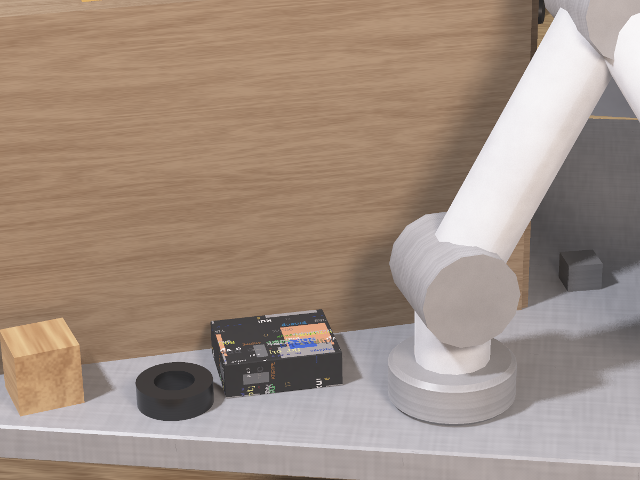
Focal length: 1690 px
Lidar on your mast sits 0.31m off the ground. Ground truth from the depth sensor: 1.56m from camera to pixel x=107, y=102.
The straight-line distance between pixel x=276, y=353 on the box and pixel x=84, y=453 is 0.2m.
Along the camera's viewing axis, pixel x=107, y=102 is 1.56m out.
